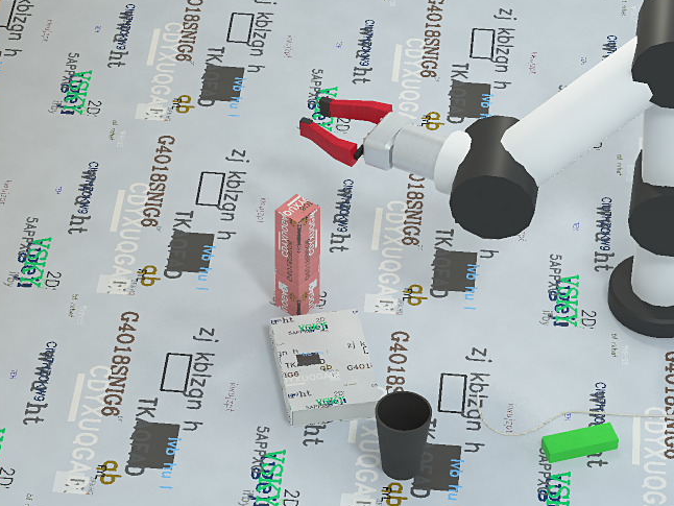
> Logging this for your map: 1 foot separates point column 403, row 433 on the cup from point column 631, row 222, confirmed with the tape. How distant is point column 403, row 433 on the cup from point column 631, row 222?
Point column 403, row 433 on the cup and point column 631, row 222 are 1 foot apart.
